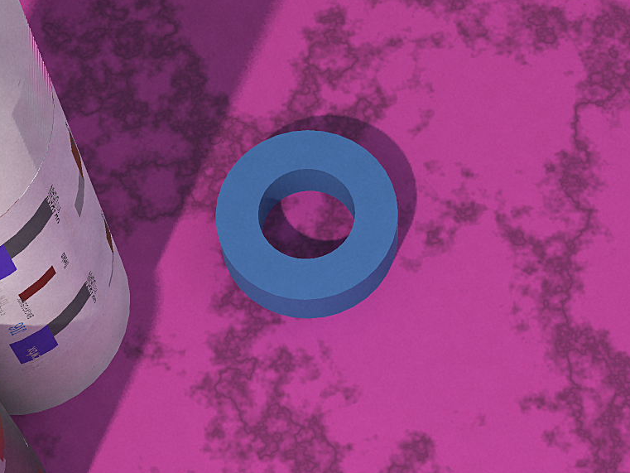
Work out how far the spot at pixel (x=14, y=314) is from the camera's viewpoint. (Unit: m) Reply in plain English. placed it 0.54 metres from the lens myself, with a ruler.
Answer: It's 0.54 metres.
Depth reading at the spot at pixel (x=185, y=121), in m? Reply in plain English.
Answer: That's 0.657 metres.
